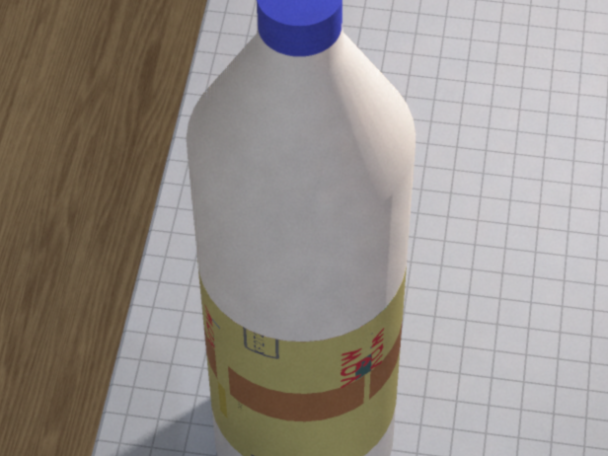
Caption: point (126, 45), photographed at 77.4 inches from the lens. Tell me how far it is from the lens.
77.4 inches
